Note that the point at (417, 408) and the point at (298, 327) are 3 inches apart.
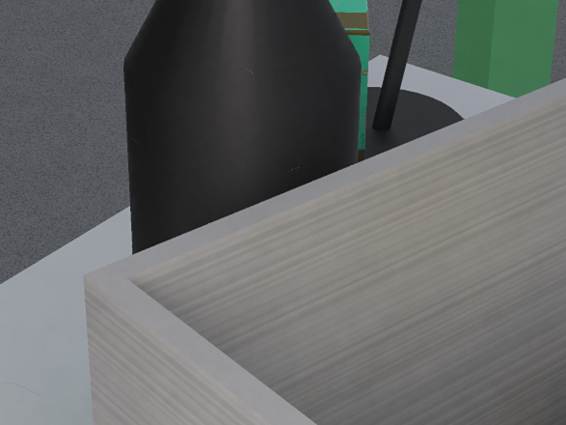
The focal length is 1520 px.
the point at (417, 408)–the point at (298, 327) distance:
3 inches
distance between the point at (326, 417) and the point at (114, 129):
69 inches
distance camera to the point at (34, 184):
81 inches
